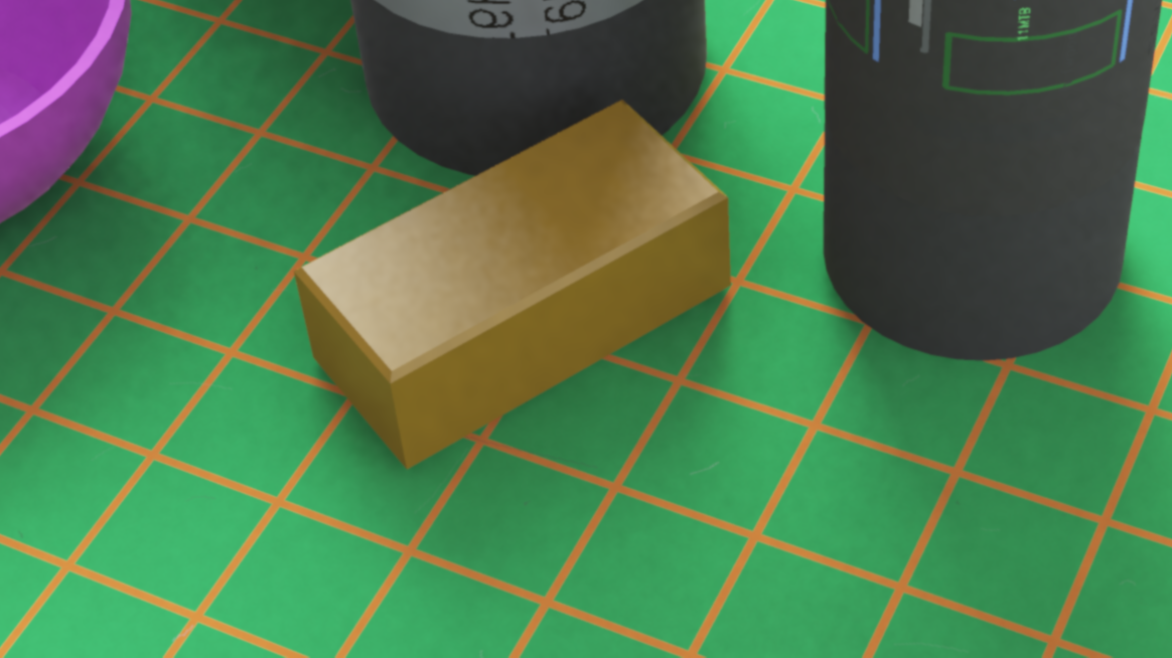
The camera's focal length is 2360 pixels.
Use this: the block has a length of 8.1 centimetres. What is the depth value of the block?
Around 43.9 centimetres.
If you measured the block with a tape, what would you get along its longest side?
8.1 centimetres.
